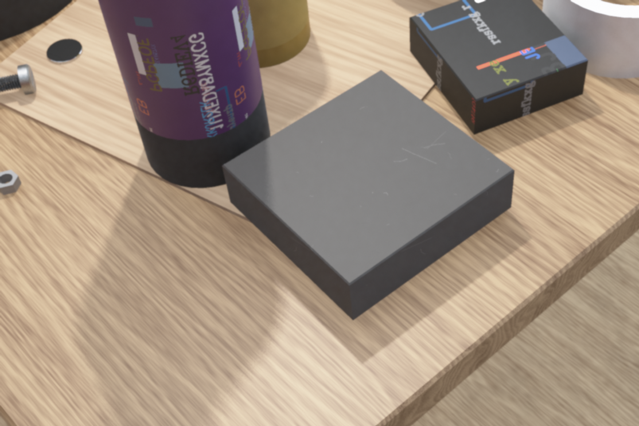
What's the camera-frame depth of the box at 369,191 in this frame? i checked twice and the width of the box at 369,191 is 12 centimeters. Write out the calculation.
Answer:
Actual size = 12.0 cm (from the question)
Edge pixels: (279, 249), (453, 124)
Size in the image = √((453 - 279)² + (249 - 124)²) = 214 px
Focal length ≈ 1020 px
Distance from the camera = focal length × actual size / size in the image = 1020 × 12.0 / 214 = 57.2 cm
